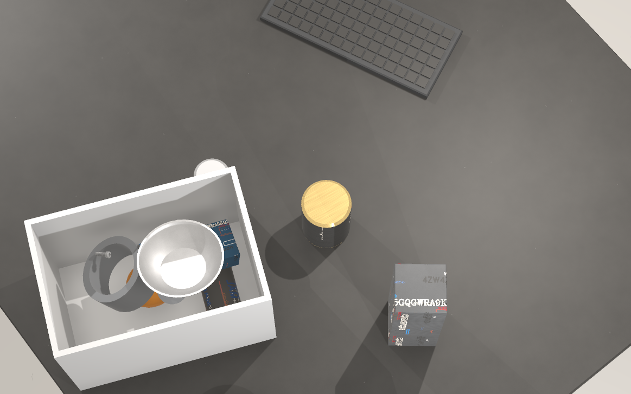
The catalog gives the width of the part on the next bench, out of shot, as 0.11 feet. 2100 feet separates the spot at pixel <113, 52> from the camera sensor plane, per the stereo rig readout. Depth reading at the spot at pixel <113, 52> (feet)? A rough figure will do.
About 7 feet, going by the photo. Is 2100 feet a typo?
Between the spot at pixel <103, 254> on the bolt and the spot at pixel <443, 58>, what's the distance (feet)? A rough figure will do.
2 feet
